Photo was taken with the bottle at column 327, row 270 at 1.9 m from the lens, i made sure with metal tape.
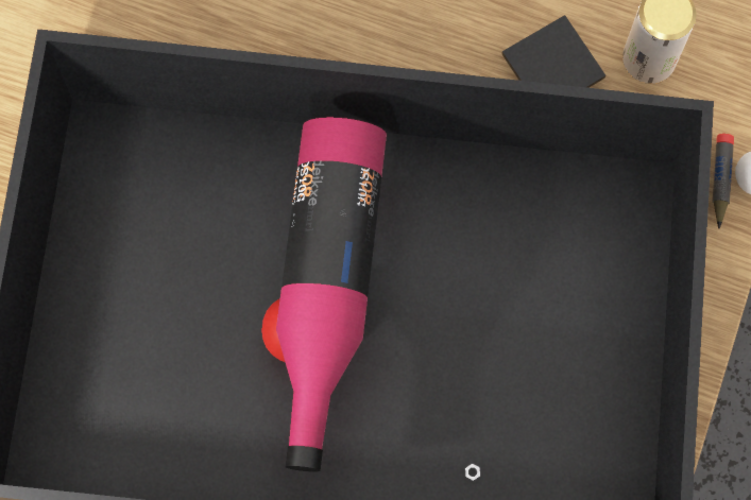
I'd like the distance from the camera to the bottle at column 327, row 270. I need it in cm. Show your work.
Distance from the camera ≈ 190.0 cm, as given
So the depth is 190.0 cm.
